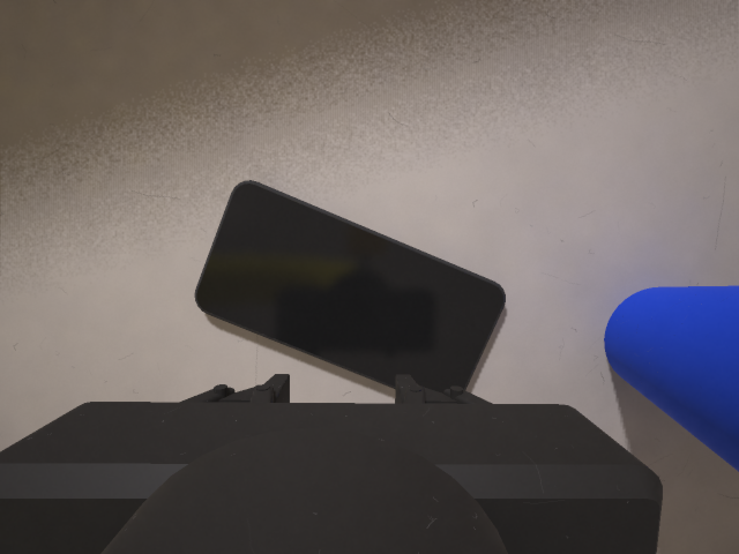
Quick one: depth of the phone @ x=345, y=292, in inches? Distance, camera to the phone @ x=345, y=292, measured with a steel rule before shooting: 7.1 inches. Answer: 7.1 inches.
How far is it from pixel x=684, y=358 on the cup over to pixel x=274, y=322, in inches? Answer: ~6.9 inches.
